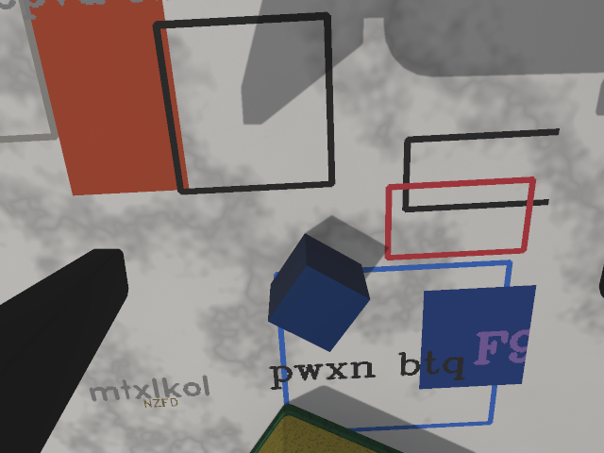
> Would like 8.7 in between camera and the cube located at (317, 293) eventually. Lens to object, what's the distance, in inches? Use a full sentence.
The cube located at (317, 293) has a depth from the camera of 7.1 in.
